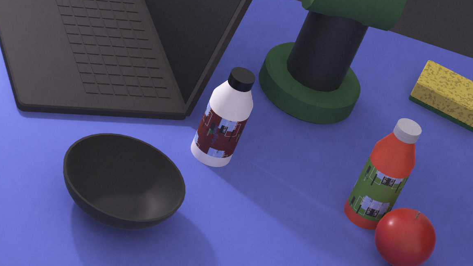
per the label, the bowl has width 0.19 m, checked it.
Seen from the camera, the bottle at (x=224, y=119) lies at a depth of 2.47 m.
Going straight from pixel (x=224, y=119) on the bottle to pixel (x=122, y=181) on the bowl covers 0.19 m.
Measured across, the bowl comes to 0.19 m.
